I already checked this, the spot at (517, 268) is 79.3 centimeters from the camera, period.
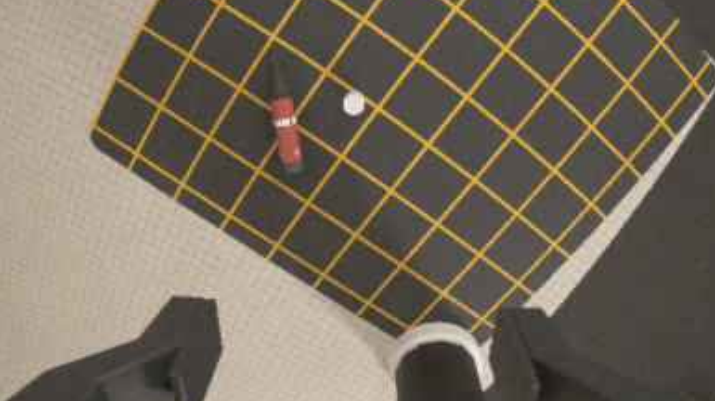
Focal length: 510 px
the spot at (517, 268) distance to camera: 79.3 centimeters.
